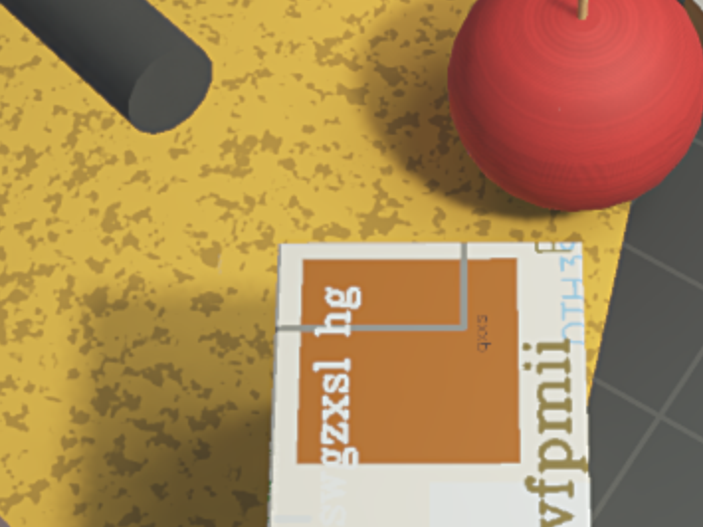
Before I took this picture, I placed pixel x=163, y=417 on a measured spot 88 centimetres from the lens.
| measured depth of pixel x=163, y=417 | 88 centimetres |
